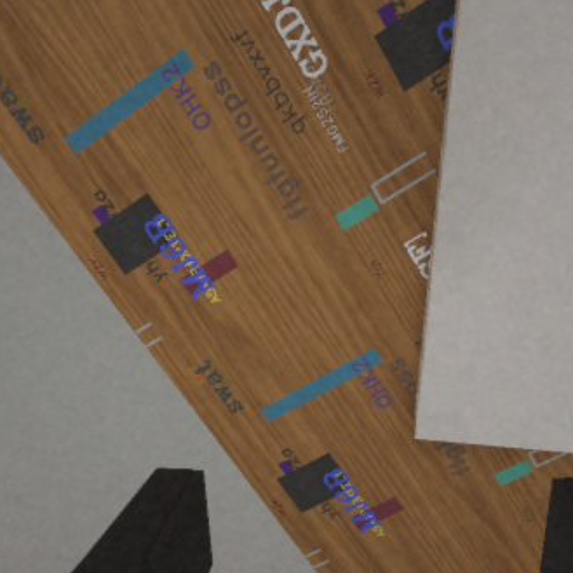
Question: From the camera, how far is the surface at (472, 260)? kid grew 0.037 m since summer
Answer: 0.239 m

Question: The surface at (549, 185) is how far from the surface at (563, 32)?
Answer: 0.057 m

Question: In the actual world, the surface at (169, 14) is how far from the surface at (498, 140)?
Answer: 0.152 m

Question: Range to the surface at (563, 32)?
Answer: 0.211 m

